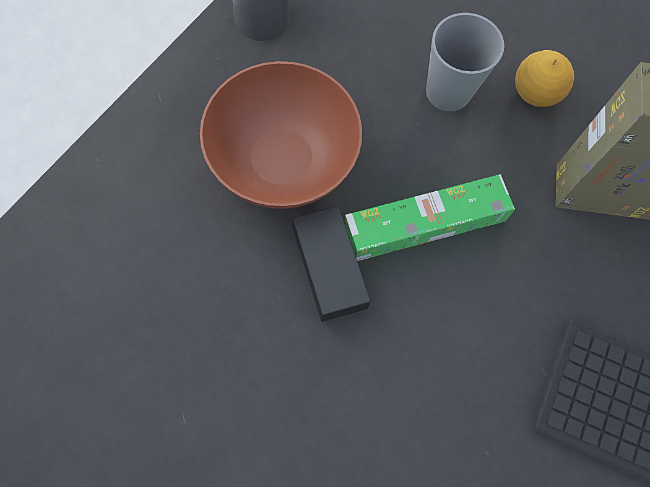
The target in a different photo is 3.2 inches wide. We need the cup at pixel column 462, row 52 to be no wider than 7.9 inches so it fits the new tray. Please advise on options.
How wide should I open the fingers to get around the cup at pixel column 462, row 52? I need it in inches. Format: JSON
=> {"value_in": 4.4}
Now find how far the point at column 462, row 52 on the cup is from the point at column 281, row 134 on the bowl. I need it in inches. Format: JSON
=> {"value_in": 9.7}
